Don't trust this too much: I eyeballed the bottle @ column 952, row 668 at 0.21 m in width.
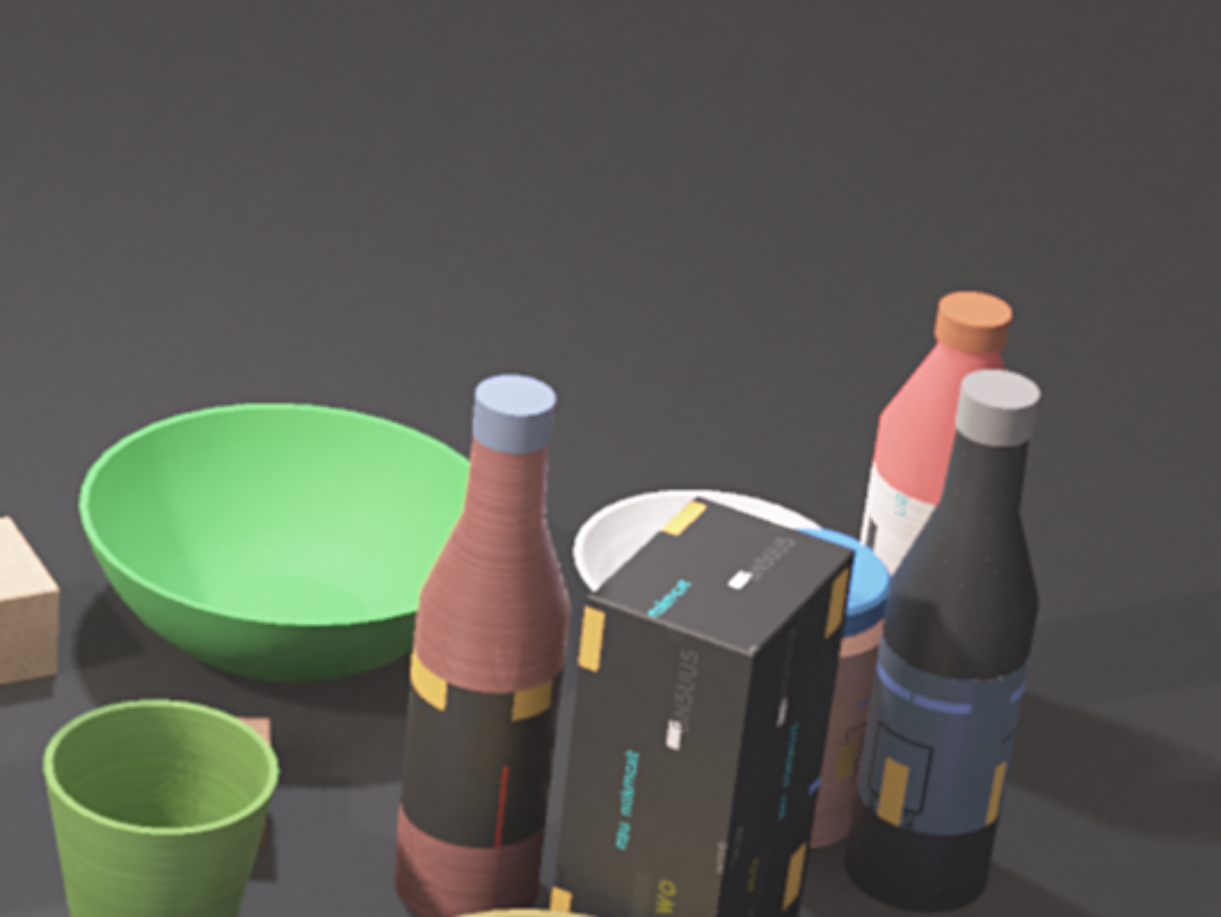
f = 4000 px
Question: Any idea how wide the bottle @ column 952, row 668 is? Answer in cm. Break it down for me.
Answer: Depth ≈ 159.7 cm
Edges: (884, 628), (1030, 654)
Size in pixels = √((1030 - 884)² + (654 - 628)²) = 148 px
Actual size = depth · size in pixels / focal length = 159.7 · 148 / 4000 = 5.9 cm
